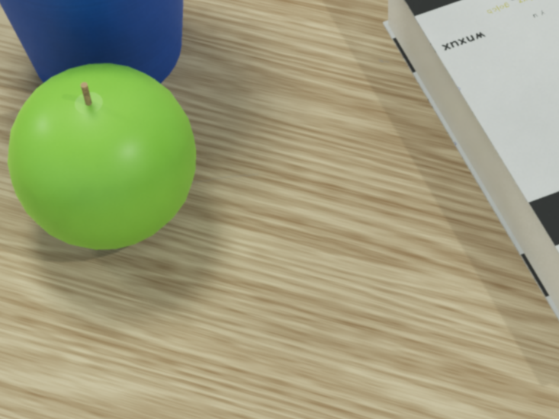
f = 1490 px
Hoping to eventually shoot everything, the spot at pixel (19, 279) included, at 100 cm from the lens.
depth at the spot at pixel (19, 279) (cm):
56
